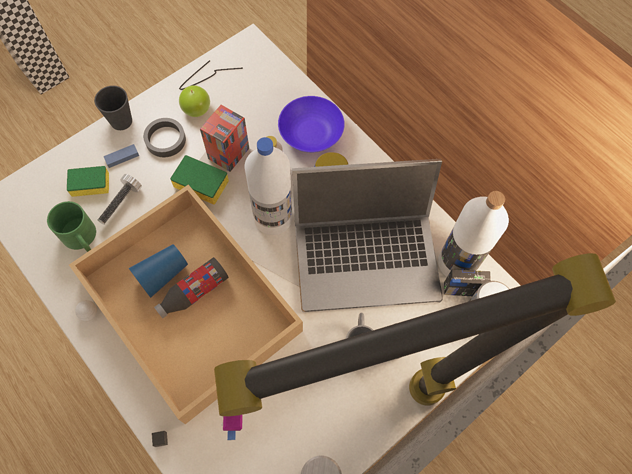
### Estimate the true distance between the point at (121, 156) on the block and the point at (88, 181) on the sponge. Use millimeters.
100 millimeters

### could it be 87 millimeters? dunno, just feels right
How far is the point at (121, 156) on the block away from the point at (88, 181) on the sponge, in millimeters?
100 millimeters

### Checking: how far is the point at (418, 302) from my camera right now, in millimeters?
1337 millimeters

